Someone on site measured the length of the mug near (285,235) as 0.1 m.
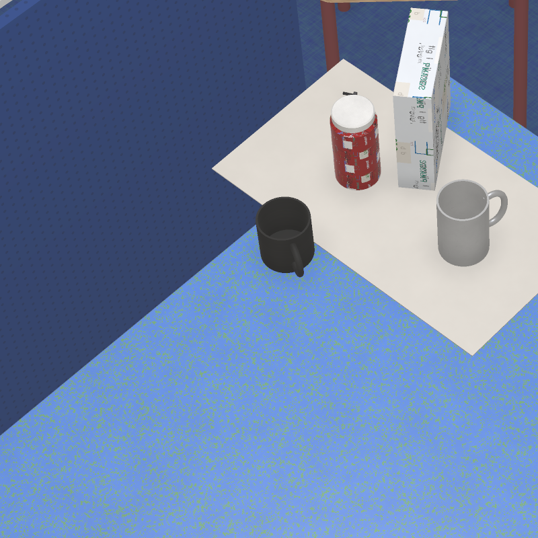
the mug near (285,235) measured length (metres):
0.1
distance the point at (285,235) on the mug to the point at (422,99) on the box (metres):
0.3
